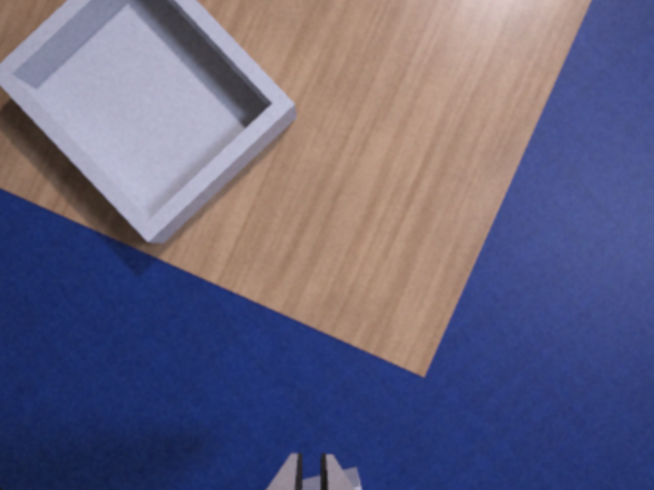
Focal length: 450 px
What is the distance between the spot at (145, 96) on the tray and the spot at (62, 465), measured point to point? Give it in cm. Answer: 17.2 centimeters
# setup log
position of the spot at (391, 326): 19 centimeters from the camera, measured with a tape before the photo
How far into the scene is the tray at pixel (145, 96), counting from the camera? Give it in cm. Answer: 18.8 centimeters
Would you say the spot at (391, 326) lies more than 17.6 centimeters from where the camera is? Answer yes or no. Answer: yes
